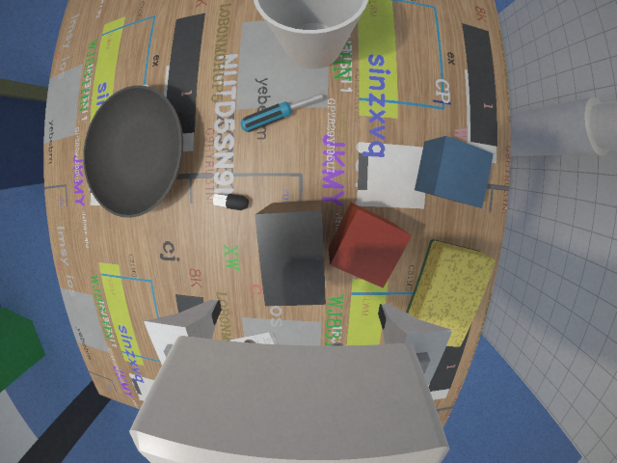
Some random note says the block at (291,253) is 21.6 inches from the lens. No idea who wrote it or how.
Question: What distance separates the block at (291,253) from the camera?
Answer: 8.5 inches

